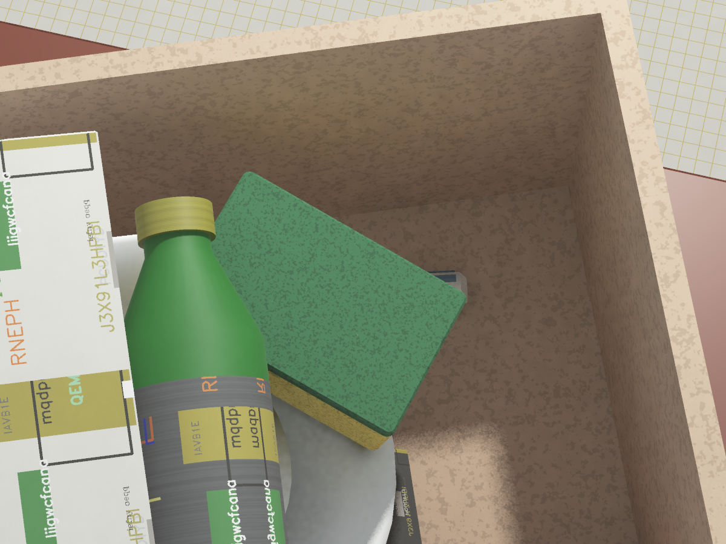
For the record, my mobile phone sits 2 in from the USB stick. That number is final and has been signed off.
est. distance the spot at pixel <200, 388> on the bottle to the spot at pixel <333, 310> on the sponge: 3 in
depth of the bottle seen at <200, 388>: 29 in
